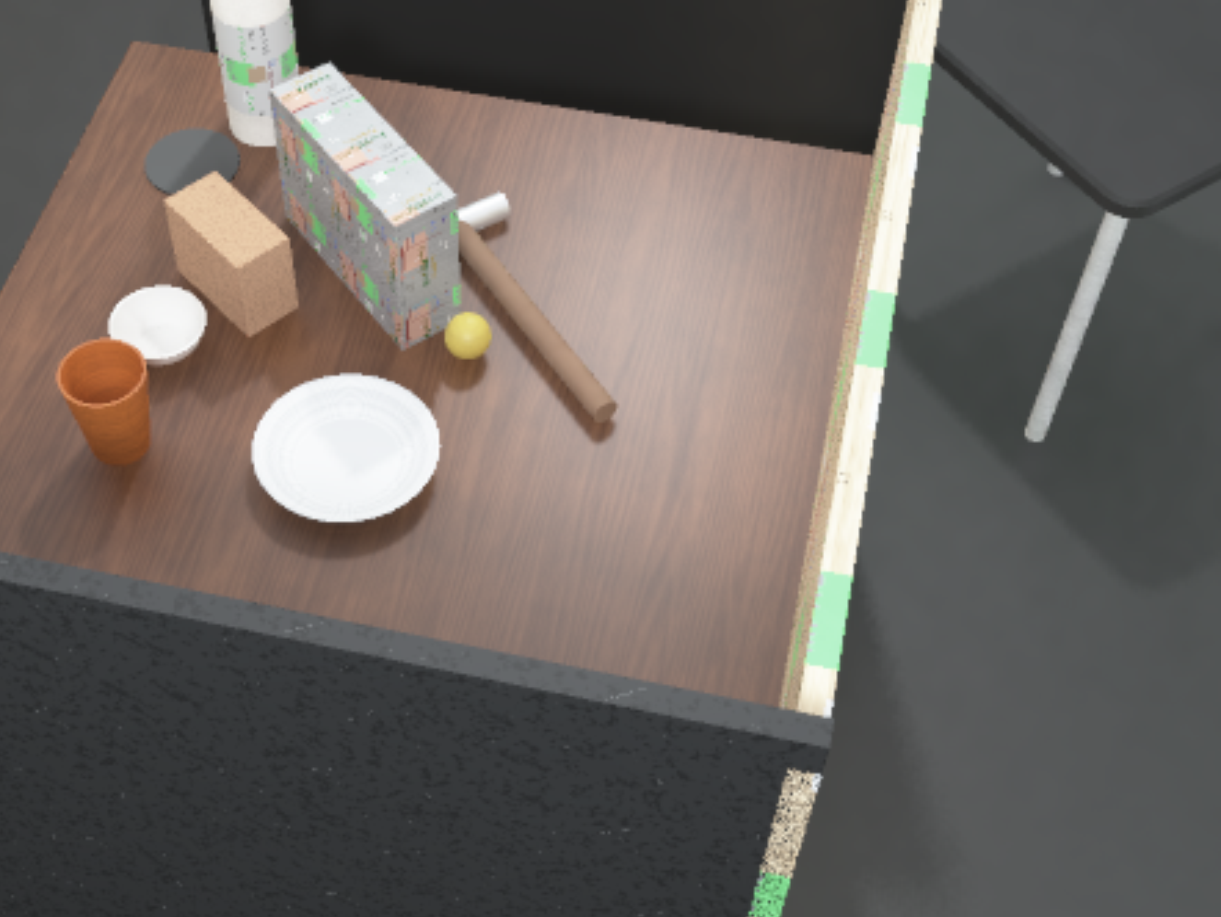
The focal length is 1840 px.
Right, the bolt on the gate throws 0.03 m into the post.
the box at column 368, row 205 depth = 1.6 m
